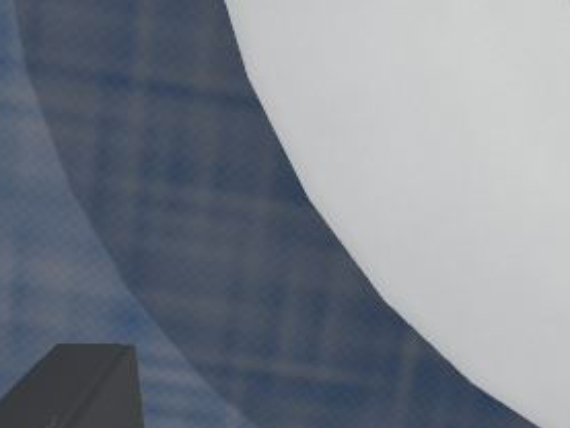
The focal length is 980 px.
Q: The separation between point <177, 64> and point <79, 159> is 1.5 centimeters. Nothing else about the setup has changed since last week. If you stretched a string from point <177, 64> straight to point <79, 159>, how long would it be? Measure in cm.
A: I get 1.5 centimeters.
